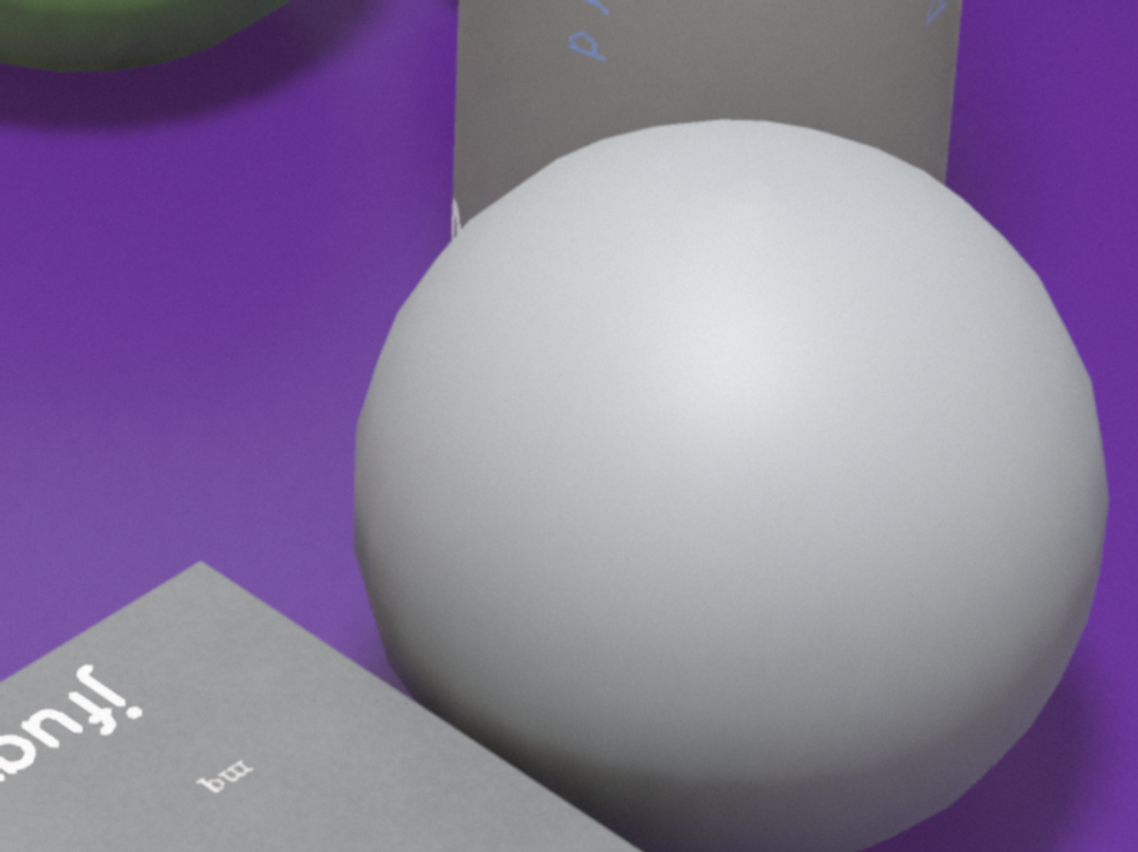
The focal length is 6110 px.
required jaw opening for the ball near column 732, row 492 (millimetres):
65
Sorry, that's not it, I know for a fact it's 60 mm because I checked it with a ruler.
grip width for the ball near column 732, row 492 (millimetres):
60
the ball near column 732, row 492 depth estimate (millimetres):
468
